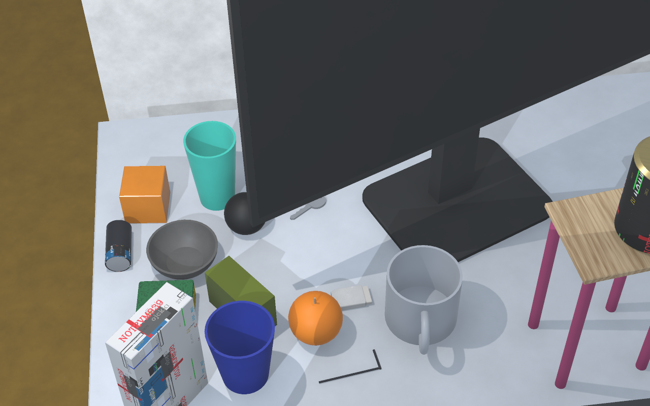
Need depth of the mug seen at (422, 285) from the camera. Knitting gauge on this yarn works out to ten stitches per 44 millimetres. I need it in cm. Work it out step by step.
Physical span ≈ 8.7 cm
Endpoints: (385, 295), (459, 304)
Span in pixels = √((459 − 385)² + (304 − 295)²) = 75 px
Focal length ≈ 1060 px
Depth = focal length × physical span / span in pixels = 1060 × 8.7 / 75 = 123.0 cm
